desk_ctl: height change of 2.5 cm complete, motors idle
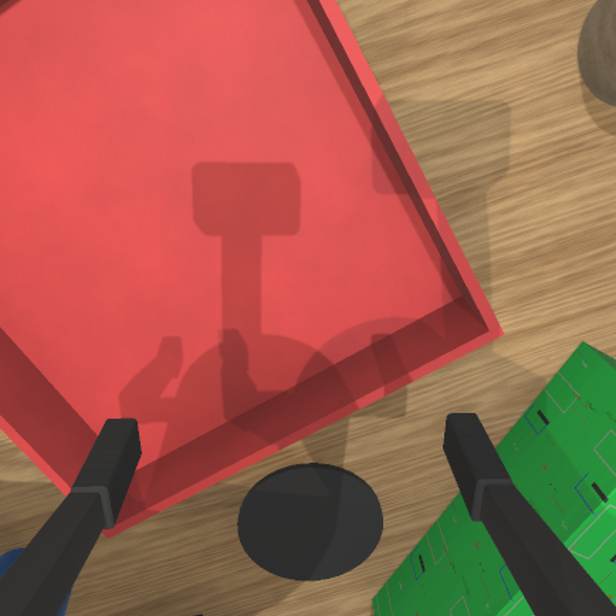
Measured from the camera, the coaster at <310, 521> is 32.4 cm away.
